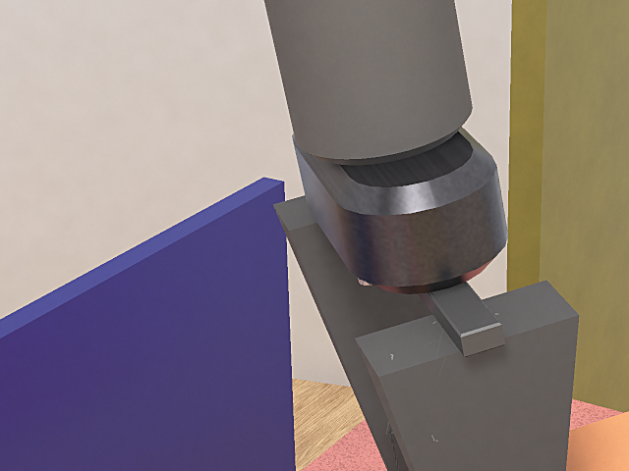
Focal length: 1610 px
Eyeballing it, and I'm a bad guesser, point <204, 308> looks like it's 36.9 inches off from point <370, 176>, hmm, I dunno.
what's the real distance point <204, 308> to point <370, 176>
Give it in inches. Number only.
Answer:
34
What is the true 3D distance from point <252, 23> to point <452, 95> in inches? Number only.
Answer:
93.8
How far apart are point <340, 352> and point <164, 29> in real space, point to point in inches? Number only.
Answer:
94.1
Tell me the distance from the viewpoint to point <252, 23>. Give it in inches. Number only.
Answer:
107.5
